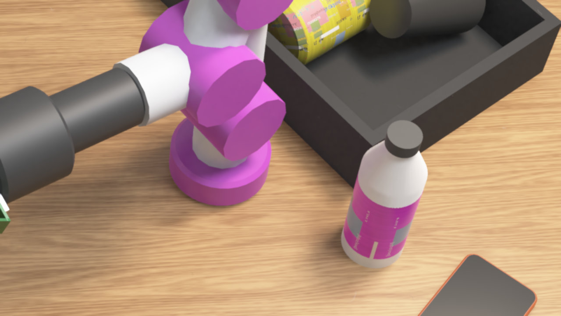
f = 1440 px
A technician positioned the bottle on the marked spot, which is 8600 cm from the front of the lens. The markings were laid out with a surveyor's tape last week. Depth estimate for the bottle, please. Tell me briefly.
About 122 cm, going by the photo. Is 8600 cm a typo?
